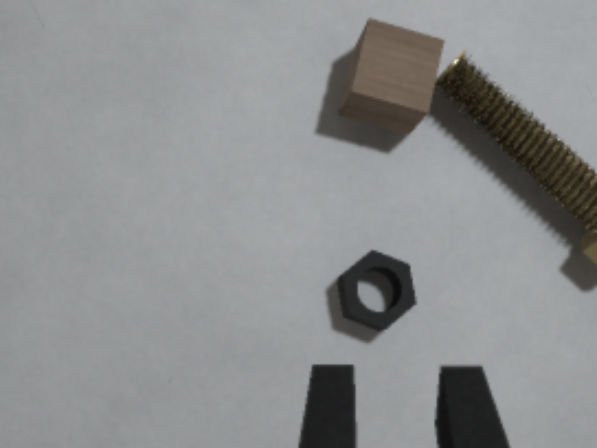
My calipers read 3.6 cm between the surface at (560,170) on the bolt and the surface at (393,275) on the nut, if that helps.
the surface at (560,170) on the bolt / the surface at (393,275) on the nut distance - 3.6 cm
